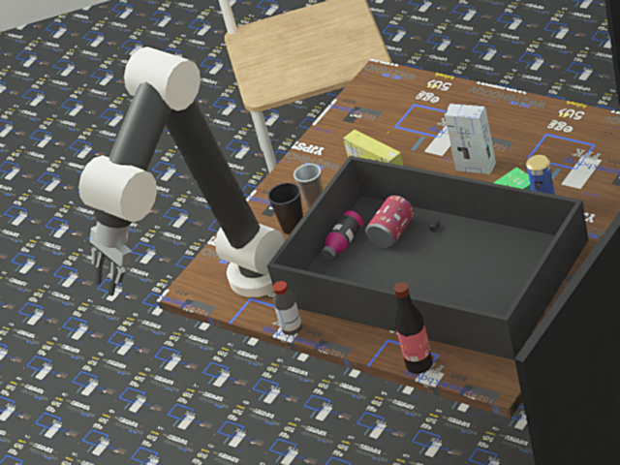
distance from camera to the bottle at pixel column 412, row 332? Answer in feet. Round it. 14
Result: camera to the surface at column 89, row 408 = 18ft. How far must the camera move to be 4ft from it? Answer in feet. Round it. 14
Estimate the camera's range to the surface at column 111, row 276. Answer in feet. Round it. 14
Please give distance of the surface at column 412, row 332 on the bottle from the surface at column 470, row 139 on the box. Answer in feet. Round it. 2
